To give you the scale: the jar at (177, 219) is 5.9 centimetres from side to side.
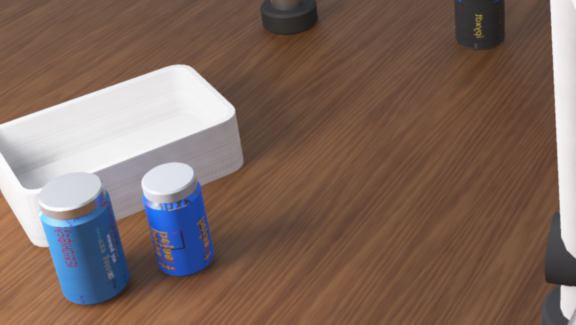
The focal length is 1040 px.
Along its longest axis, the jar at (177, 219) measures 12.4 centimetres.
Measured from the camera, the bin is 136.5 centimetres away.
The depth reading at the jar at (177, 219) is 108.5 centimetres.
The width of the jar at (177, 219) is 5.9 centimetres.
